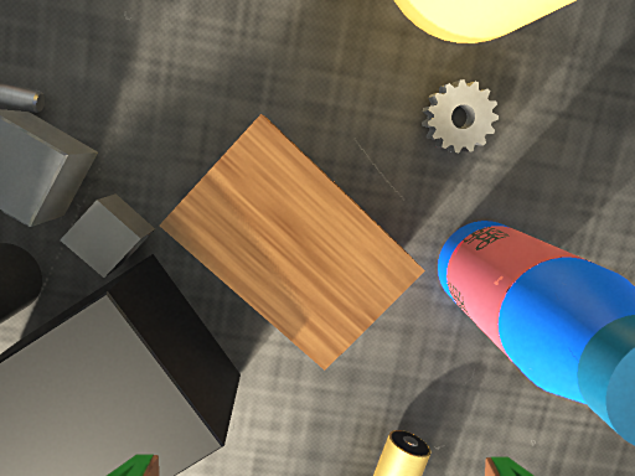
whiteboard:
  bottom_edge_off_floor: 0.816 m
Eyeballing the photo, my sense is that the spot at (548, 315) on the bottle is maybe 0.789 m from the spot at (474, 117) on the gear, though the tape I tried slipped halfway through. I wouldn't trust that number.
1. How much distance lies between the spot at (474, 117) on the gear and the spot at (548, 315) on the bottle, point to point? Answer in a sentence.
The vector from the spot at (474, 117) on the gear to the spot at (548, 315) on the bottle has a length of 0.104 m.
